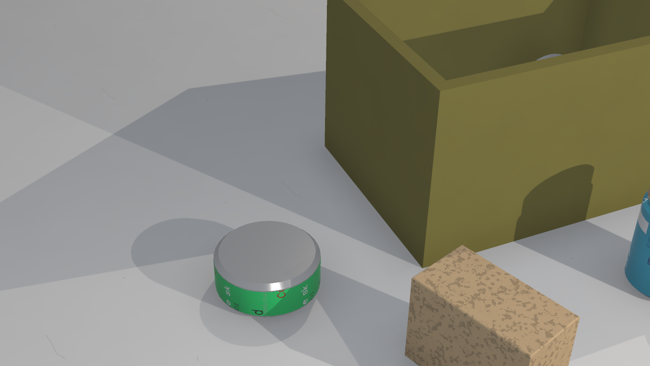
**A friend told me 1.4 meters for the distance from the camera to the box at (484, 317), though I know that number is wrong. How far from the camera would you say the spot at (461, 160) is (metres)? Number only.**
0.72

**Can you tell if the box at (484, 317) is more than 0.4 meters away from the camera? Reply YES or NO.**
YES

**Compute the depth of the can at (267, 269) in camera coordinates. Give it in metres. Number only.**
0.72

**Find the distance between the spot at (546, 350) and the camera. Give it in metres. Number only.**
0.6

